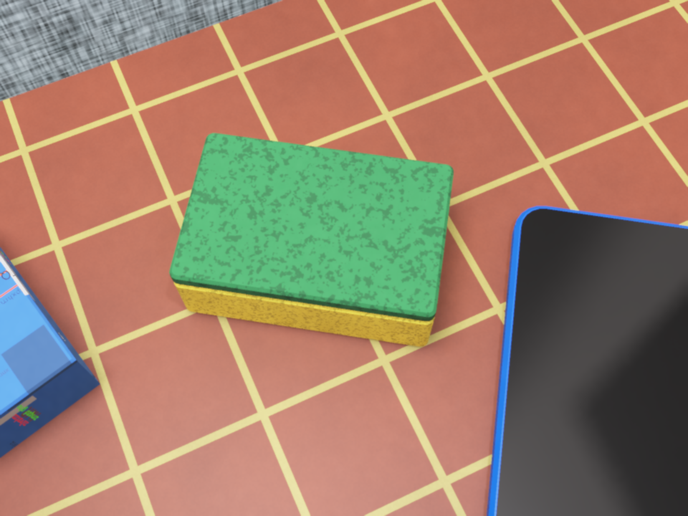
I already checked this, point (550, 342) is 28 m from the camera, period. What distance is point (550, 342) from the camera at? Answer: Roughly 28cm. The 28 m figure must have the wrong number or unit.
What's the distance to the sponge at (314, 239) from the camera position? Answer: 27cm.
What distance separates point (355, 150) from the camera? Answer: 32cm.
